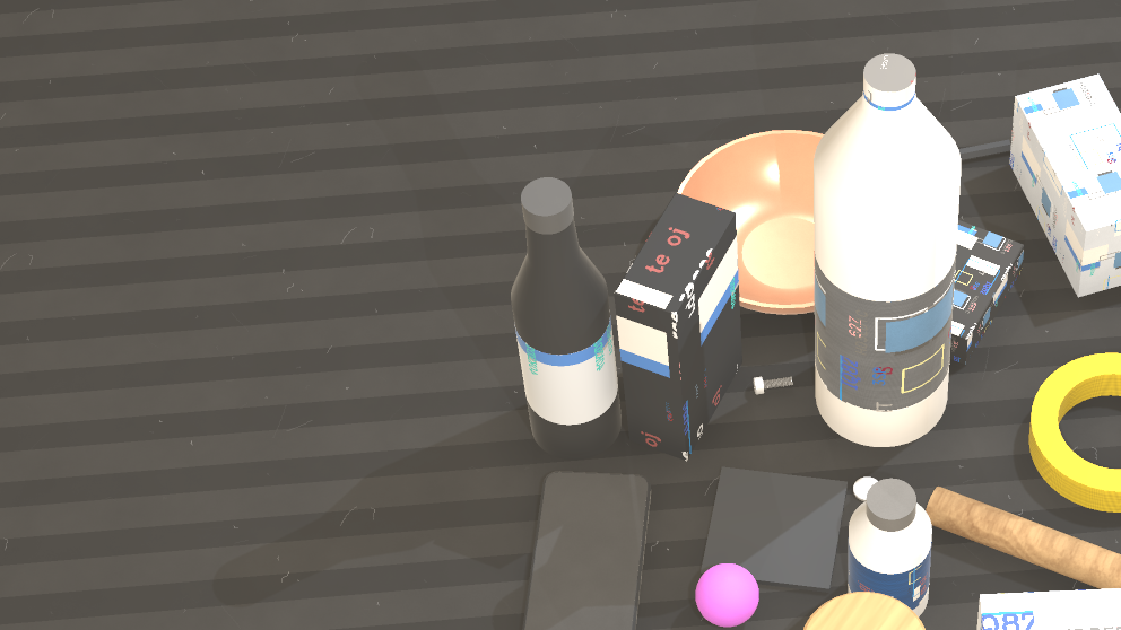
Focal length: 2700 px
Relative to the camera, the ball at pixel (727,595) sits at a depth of 1.66 m.
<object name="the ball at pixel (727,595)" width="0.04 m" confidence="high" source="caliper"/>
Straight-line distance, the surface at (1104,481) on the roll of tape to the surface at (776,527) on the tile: 0.22 m.
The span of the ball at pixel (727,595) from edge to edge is 0.04 m.
